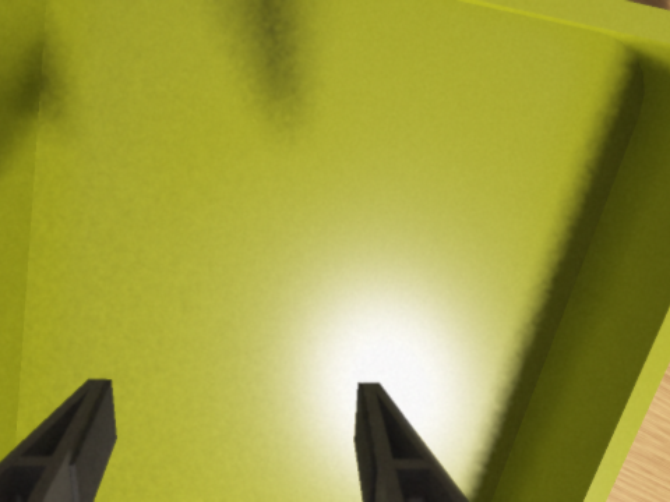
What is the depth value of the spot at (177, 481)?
243 mm

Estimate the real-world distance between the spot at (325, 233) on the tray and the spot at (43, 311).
92 mm

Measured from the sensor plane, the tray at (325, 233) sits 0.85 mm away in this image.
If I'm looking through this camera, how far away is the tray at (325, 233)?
That 0.85 mm doesn't fit this picture. I'd estimate 213 mm.

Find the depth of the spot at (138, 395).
229 mm

